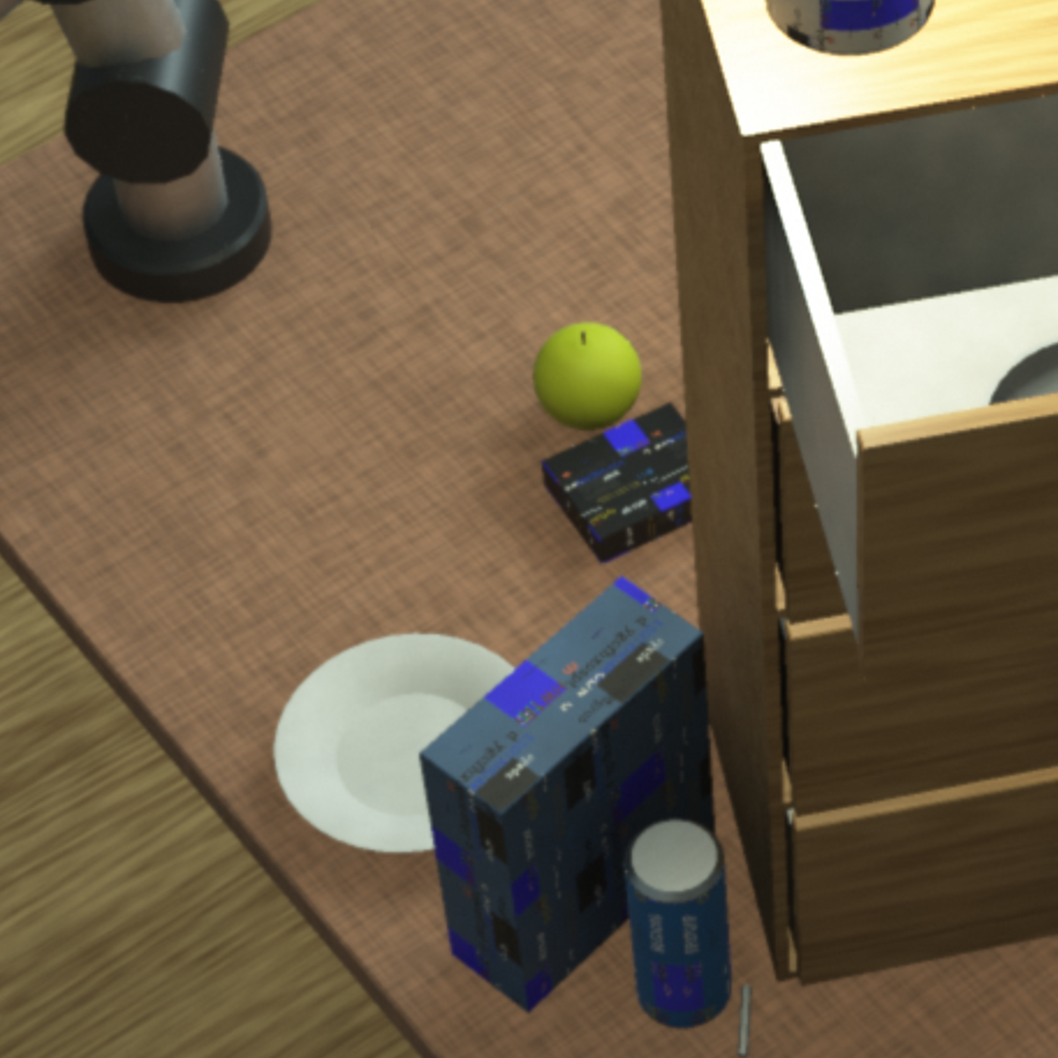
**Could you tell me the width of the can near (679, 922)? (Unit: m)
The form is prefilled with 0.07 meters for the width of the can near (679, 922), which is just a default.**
0.05 meters.

